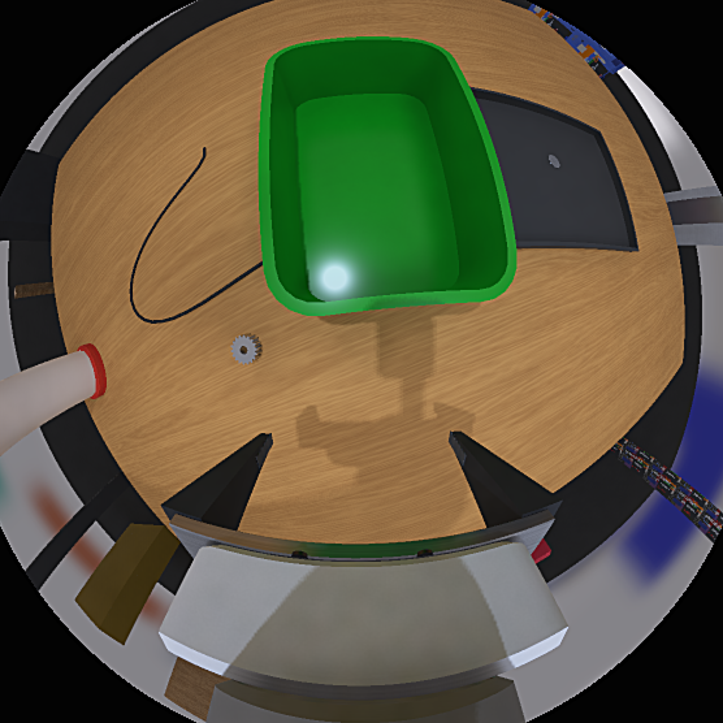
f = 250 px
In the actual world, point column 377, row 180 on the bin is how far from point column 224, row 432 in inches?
Straight line: 12.6 in.

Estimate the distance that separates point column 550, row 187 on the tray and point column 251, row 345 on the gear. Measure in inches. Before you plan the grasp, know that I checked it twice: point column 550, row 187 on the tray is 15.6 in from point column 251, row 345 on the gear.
Straight line: 15.6 in.

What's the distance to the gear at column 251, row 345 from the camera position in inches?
The depth is 8.6 in.

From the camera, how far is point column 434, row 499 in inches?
11.4 in.

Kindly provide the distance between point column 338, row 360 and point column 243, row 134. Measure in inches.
It comes to 11.4 in.

